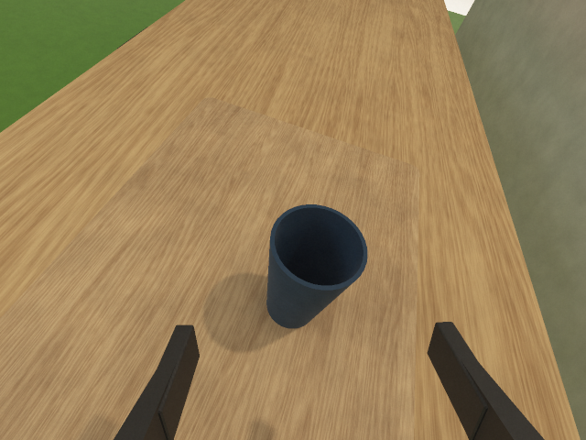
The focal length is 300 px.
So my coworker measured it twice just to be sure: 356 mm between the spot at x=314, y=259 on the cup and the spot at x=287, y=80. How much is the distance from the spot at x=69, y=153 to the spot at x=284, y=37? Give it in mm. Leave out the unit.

441

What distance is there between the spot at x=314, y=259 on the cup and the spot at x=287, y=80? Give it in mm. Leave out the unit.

356

